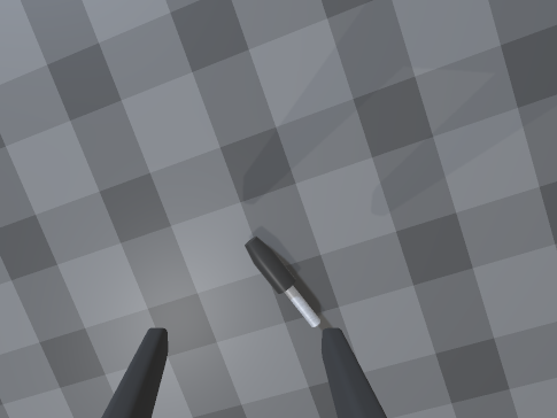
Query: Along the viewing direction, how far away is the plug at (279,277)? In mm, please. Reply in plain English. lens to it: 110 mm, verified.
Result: The plug at (279,277) has a depth from the camera of 110 mm.
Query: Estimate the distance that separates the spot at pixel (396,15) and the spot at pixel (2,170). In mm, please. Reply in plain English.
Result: Between the spot at pixel (396,15) and the spot at pixel (2,170), the distance is 109 mm.
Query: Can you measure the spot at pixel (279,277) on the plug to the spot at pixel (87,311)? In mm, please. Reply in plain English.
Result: A string stretched from the spot at pixel (279,277) on the plug to the spot at pixel (87,311) would measure 57 mm.
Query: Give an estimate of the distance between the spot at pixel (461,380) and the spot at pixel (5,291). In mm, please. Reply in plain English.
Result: A string stretched from the spot at pixel (461,380) to the spot at pixel (5,291) would measure 129 mm.
